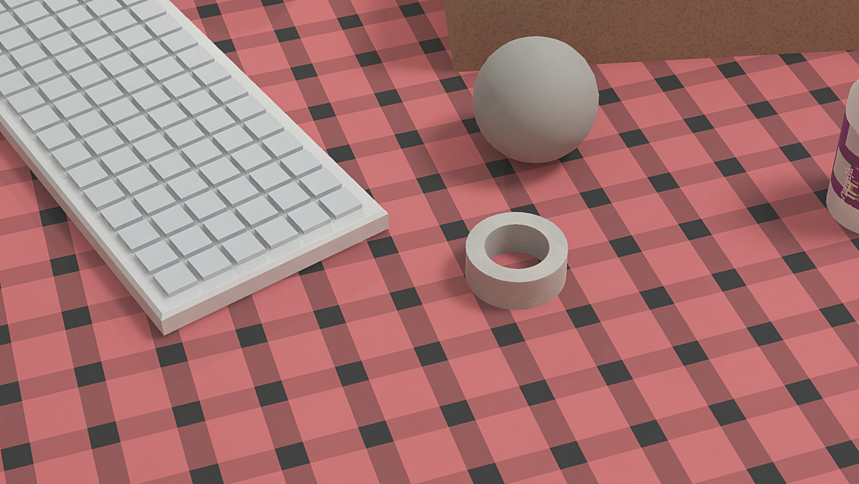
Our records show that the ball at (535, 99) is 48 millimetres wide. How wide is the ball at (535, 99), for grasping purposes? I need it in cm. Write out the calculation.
Physical span ~ 4.8 cm (given)
There's nothing to calculate: the width is 4.8 cm.
